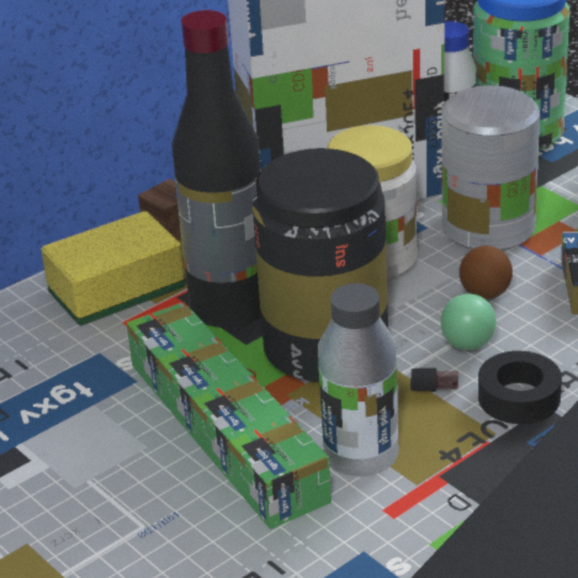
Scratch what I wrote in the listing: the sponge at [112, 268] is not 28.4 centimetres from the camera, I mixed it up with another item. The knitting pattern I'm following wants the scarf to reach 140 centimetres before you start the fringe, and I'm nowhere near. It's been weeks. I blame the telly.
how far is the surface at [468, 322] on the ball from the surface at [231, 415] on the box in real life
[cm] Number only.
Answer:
18.9
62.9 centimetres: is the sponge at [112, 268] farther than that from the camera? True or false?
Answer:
True.
